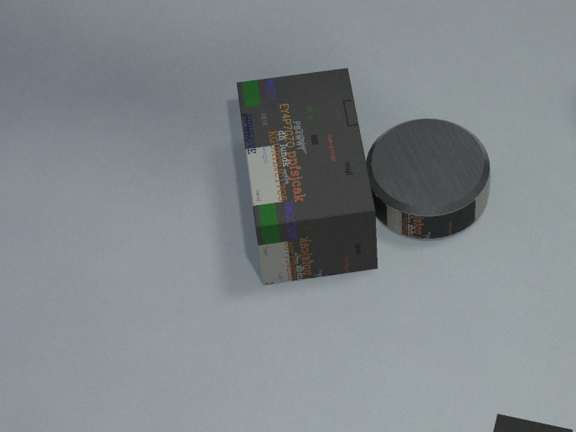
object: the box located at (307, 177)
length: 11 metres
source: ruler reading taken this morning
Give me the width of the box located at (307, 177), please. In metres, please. 0.077 metres.
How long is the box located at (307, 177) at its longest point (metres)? 11 metres can't be right. It looks like about 0.14 metres.
